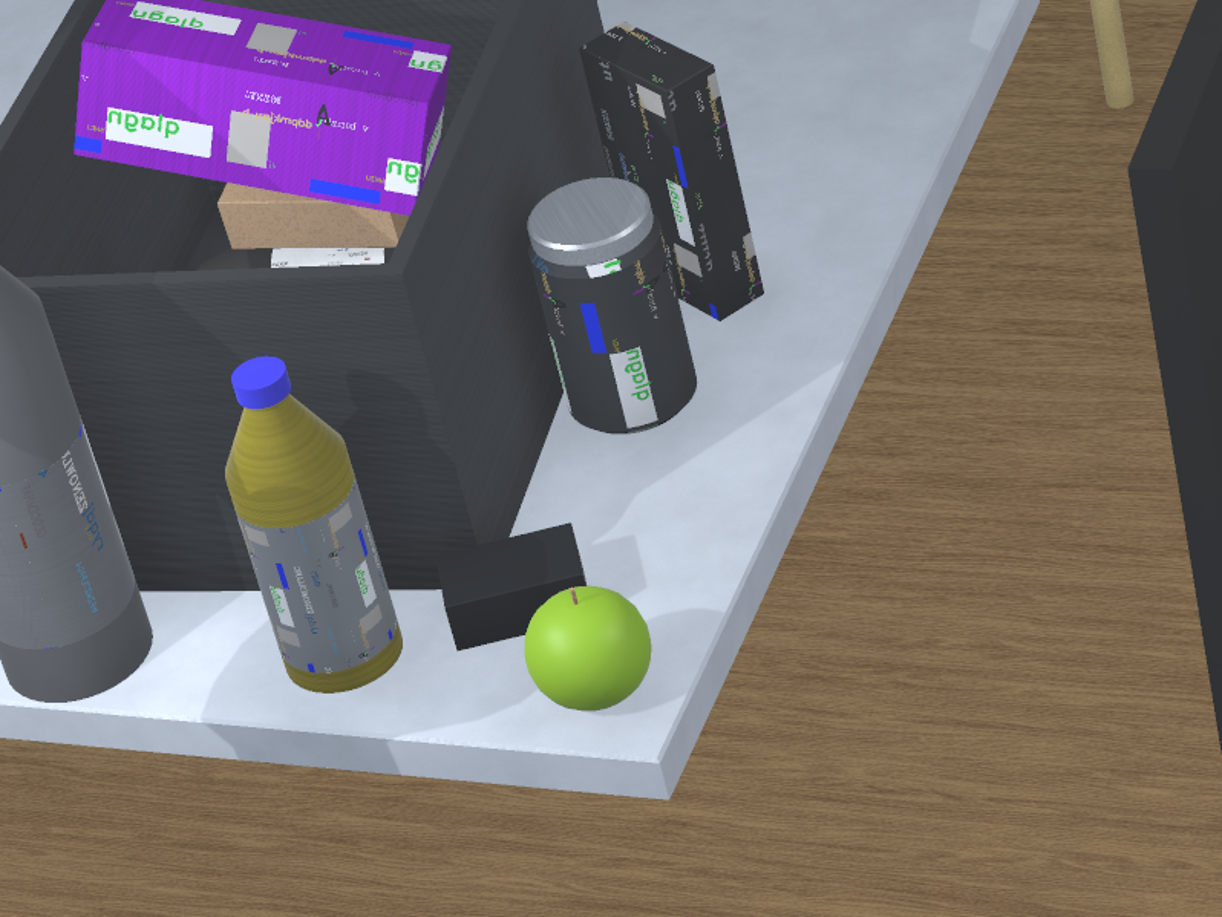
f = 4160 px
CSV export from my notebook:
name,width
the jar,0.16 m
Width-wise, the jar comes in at 0.16 m.
